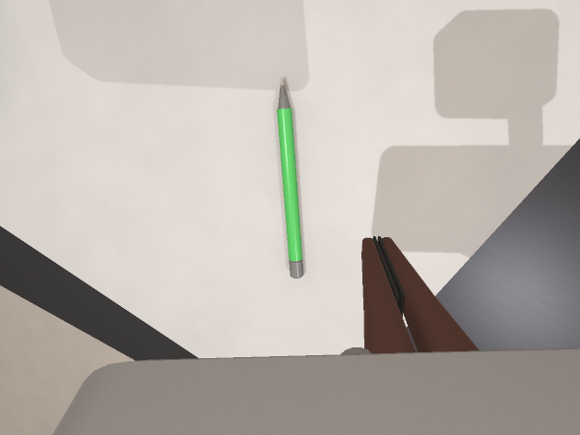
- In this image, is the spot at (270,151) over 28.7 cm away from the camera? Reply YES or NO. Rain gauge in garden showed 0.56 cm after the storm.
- NO
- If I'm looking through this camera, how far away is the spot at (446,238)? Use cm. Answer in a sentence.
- The spot at (446,238) has a depth from the camera of 22.8 cm.
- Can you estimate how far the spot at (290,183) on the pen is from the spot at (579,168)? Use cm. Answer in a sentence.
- The spot at (290,183) on the pen and the spot at (579,168) are 16.1 cm apart.
